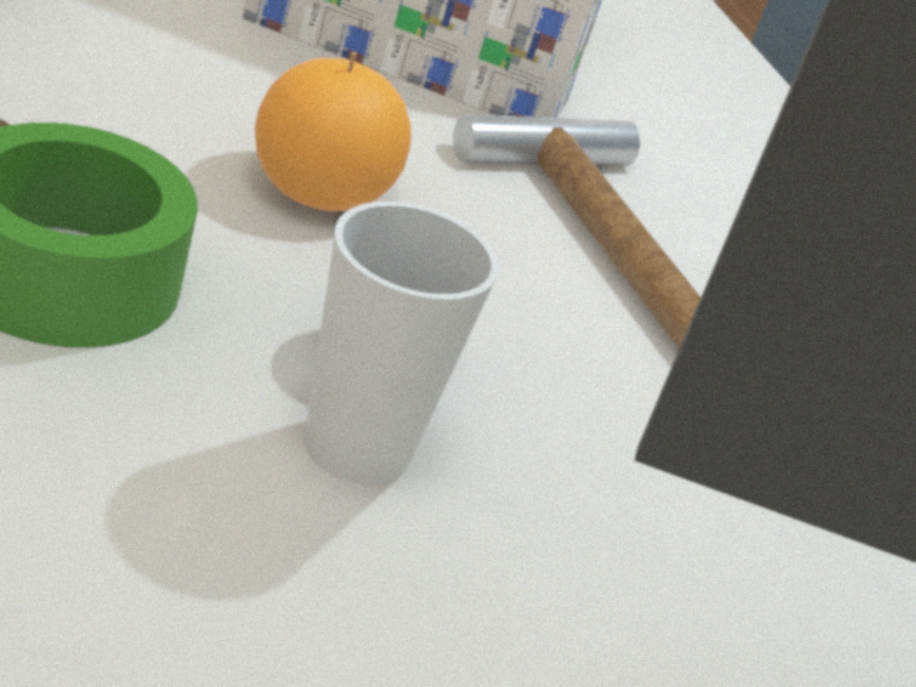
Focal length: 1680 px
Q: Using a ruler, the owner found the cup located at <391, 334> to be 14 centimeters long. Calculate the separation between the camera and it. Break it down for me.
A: True span = 14.0 cm (from the question)
Endpoints: (381, 482), (423, 206)
Apparent span = √((423 - 381)² + (482 - 206)²) = 279 px
Depth = focal length · true span / apparent span = 1680 · 14.0 / 279 = 84.3 cm
